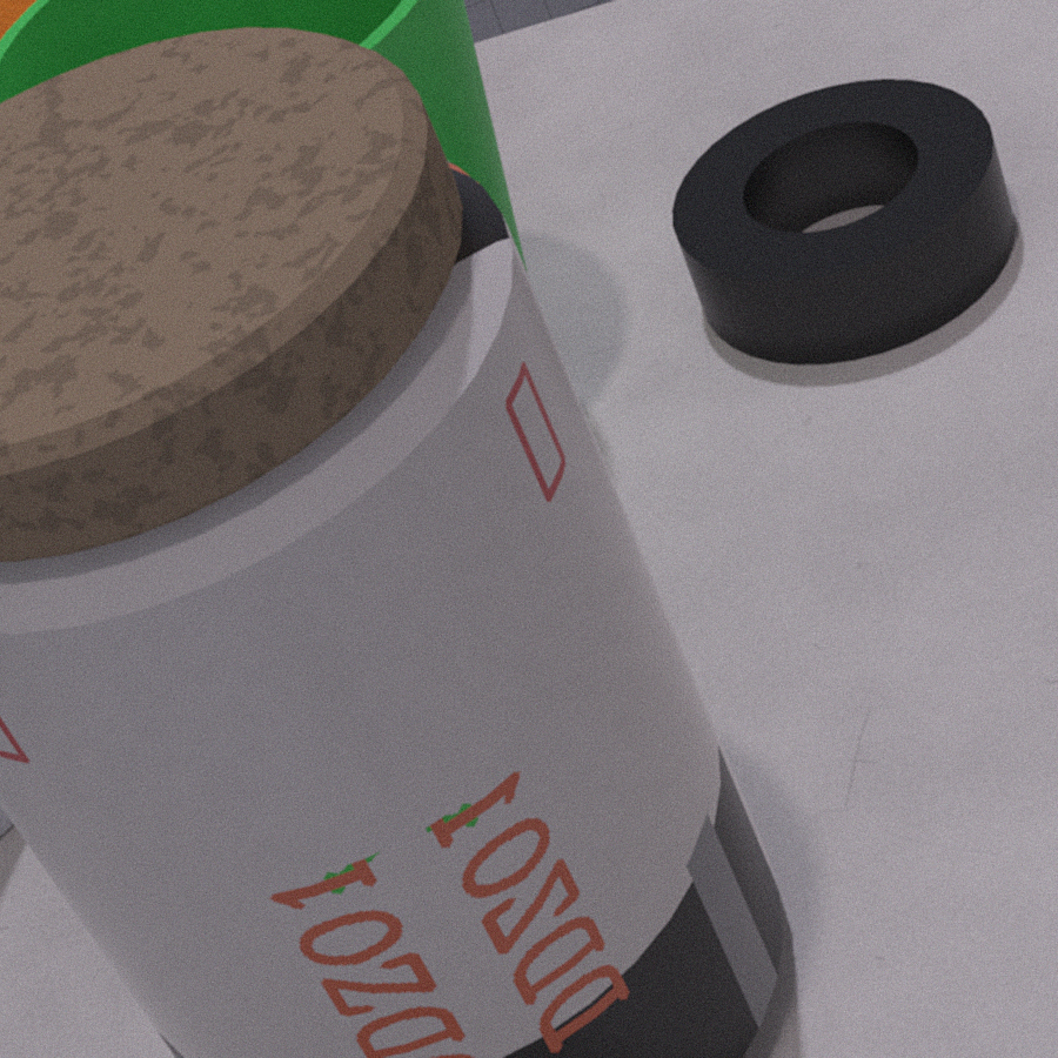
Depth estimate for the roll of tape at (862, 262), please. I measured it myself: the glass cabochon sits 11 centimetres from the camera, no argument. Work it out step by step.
Real span ≈ 5.7 cm
Endpoints: (691, 278), (999, 166)
Span in the image = √((999 - 691)² + (278 - 166)²) = 328 px
Focal length ≈ 2550 px
Depth = focal length · real span / span in the image = 2550 · 5.7 / 328 = 44.3 cm
